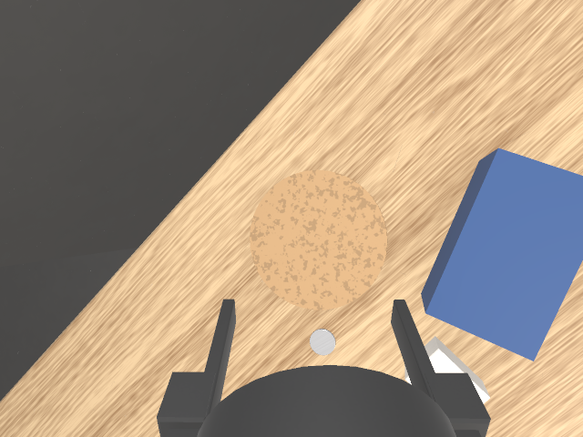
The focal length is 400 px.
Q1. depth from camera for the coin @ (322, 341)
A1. 279 mm

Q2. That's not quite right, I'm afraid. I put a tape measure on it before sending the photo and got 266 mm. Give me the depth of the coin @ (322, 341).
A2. 266 mm

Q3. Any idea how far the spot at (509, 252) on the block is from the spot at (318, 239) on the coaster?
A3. 112 mm

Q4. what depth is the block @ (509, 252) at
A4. 192 mm

